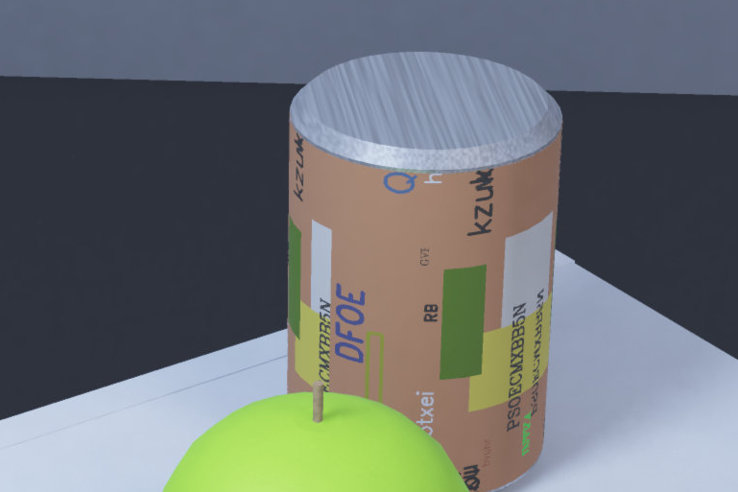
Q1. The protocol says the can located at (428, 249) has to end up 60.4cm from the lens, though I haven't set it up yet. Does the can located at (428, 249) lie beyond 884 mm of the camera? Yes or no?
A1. No

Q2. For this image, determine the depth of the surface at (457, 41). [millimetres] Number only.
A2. 4040

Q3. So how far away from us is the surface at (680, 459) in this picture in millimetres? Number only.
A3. 769

